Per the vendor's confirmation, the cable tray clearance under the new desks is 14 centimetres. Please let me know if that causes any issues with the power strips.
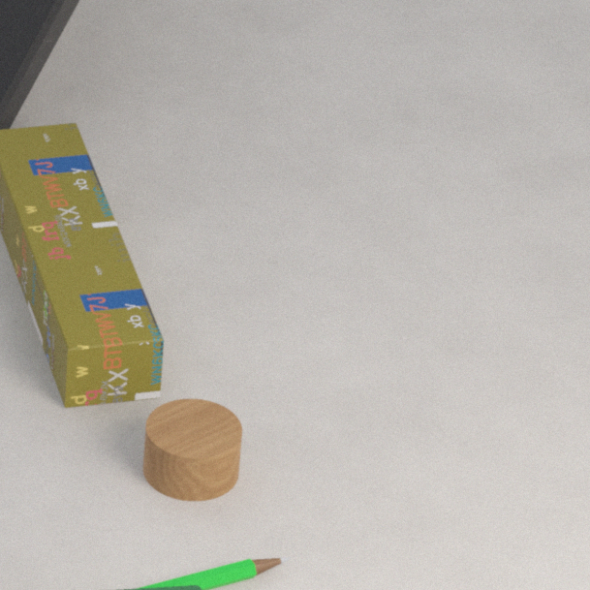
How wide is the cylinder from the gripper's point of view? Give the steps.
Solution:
Depth: about 201.7 cm
Edges: (145, 446), (239, 453)
Apparent size = sqrt((239 - 145)^2 + (453 - 446)^2) = 94 px
Focal length: about 4120 px
Actual size = depth * apparent size / focal length = 201.7 * 94 / 4120 = 4.6 cm
